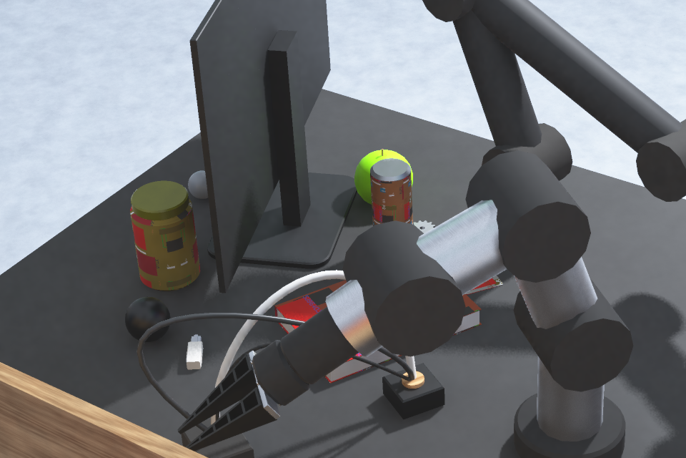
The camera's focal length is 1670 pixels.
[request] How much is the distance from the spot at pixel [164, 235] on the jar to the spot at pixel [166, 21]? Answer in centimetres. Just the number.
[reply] 281
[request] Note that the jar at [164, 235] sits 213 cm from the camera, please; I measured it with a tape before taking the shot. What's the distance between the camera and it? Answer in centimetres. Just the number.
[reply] 213
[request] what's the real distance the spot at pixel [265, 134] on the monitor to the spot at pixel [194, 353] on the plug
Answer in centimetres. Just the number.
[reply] 30
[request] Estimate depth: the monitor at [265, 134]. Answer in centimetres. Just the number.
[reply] 216
